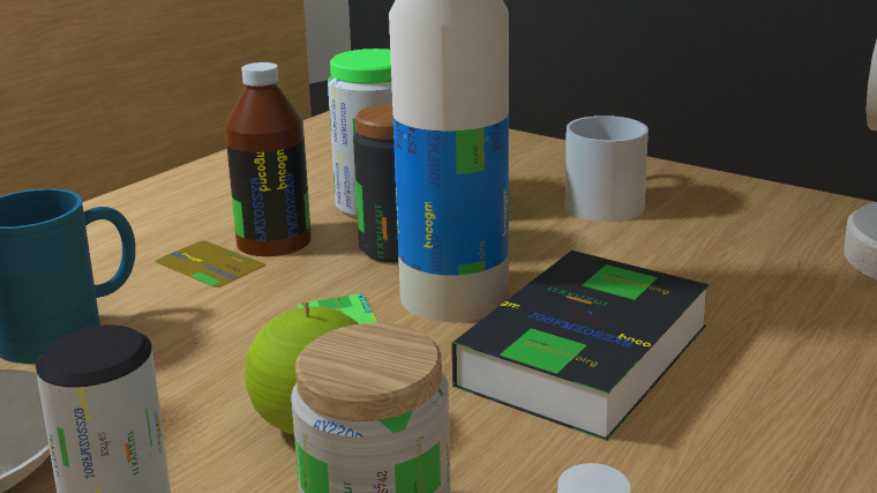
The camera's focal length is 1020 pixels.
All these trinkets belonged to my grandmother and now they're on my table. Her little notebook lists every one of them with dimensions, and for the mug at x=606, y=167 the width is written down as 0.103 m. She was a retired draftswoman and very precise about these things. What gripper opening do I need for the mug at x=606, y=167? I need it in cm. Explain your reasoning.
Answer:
Real size = 10.3 cm (as stated)
Answer: 10.3 cm
